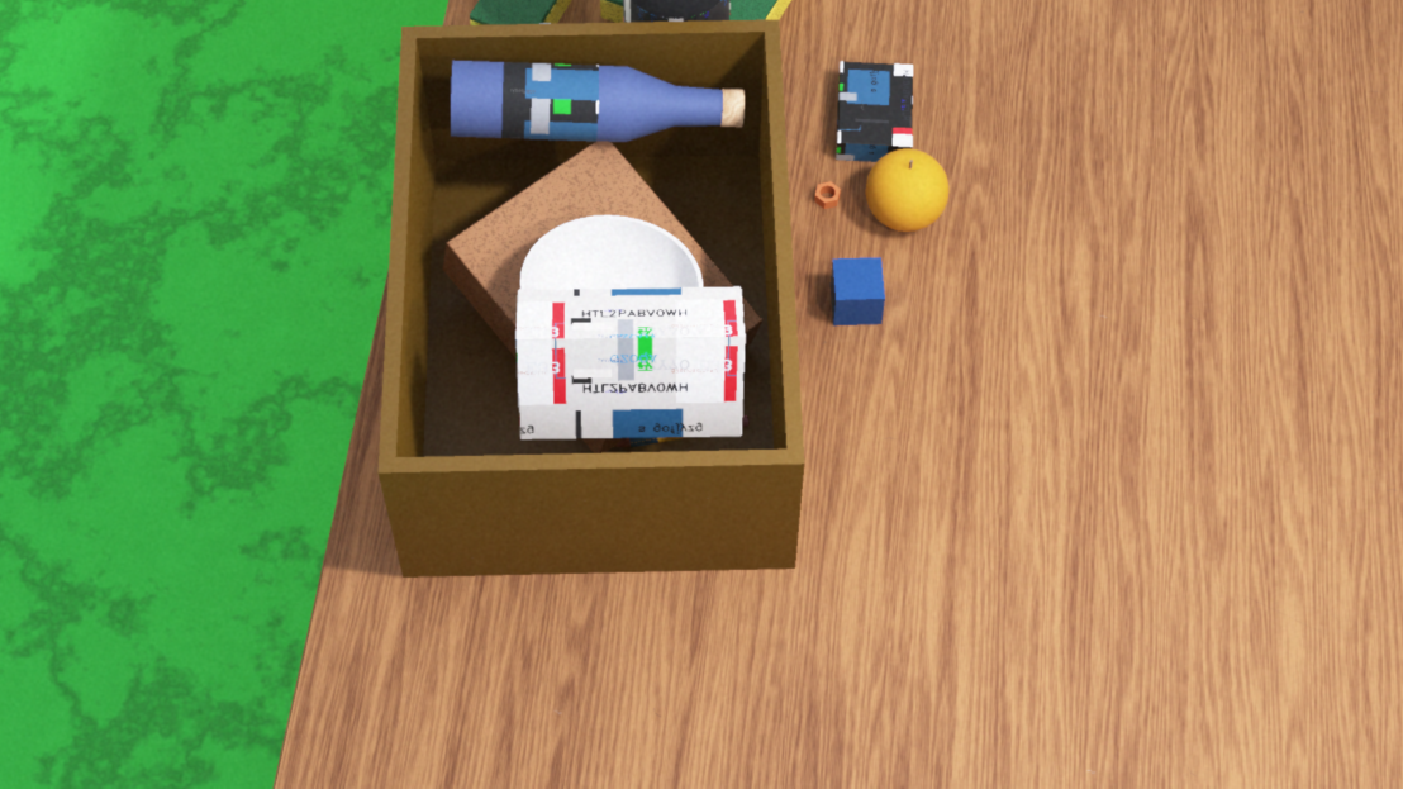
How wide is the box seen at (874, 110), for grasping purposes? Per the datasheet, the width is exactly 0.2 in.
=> 0.2 in can't be right. It looks like about 0.2 feet.
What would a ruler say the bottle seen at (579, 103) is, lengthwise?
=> I'd put the bottle seen at (579, 103) at 0.8 feet.
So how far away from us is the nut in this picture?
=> The depth is 6.5 feet.
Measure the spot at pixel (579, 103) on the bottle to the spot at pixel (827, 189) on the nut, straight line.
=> Estimated: 0.8 feet.
